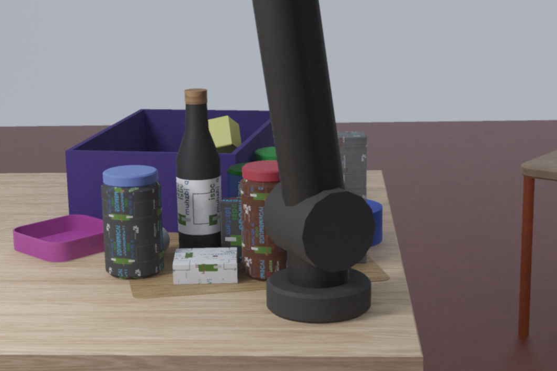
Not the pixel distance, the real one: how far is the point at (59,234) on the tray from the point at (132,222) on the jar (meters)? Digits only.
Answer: 0.27
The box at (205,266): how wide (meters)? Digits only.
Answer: 0.08
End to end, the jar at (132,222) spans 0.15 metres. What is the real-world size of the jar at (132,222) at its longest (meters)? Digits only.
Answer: 0.15
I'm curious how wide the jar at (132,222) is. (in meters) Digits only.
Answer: 0.08
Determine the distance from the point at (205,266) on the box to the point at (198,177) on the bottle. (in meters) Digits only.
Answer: 0.13
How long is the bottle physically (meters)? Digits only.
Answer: 0.22
